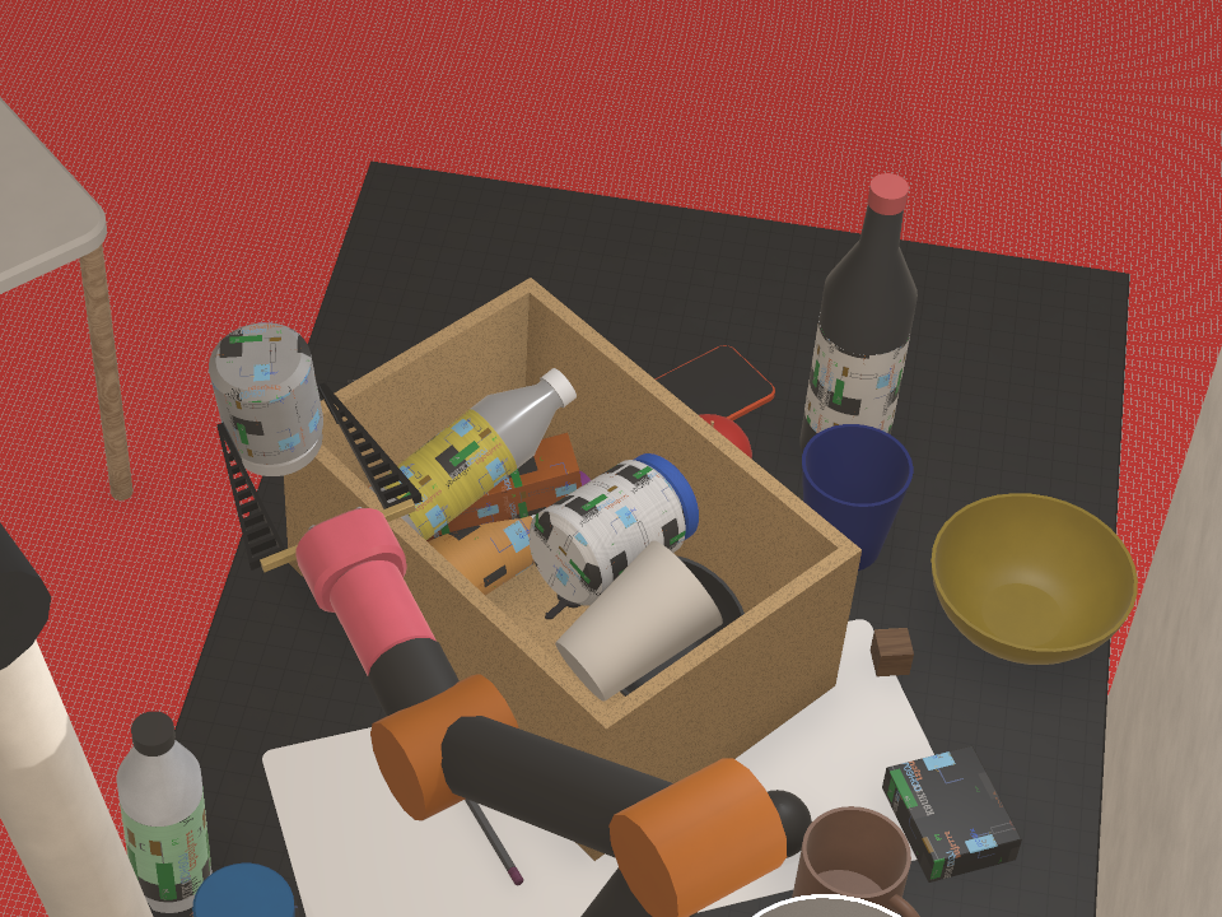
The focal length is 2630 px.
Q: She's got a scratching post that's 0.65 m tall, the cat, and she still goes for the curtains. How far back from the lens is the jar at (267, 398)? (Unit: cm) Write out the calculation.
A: Real size ≈ 11.2 cm
Endpoints: (250, 325), (287, 474)
Size in pixels = √((287 − 250)² + (474 − 325)²) = 154 px
Distance = focal length × real size ÷ size in pixels = 2630 × 11.2 ÷ 154 = 191.3 cm
